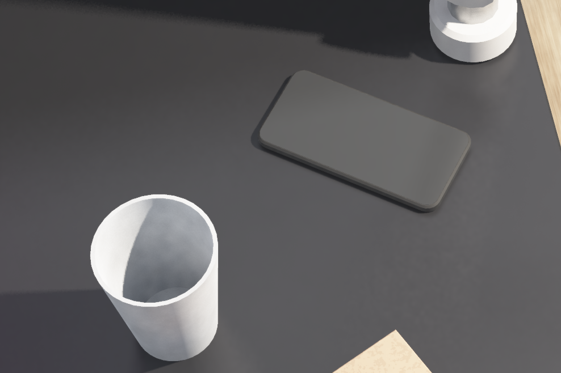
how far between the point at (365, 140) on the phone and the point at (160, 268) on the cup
19 cm
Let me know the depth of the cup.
140 cm
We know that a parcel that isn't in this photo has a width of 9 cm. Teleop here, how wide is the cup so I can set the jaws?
8 cm
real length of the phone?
15 cm
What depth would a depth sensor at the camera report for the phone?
147 cm
